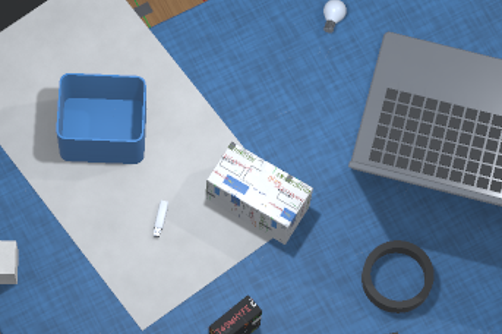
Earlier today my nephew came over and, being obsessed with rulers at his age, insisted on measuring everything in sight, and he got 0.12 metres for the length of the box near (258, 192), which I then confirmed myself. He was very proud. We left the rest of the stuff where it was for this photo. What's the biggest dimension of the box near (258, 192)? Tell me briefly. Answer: Using the given value, 0.12 metres.
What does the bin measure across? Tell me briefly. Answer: 0.11 metres wide.
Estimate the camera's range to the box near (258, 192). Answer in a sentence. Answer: It's 2.49 metres away.
